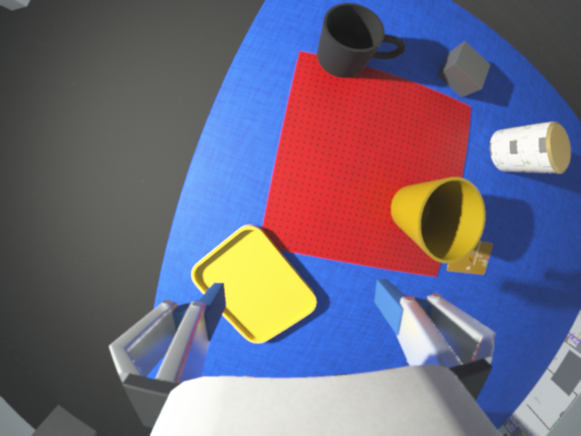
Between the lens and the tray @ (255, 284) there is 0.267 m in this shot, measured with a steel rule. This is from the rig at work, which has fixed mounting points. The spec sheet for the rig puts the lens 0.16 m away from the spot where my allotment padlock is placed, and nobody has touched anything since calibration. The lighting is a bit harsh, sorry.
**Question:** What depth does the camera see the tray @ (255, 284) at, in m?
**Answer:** 0.267 m.

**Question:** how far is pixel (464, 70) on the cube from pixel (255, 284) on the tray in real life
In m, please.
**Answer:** About 0.316 m.

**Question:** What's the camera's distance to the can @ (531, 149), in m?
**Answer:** About 0.174 m.

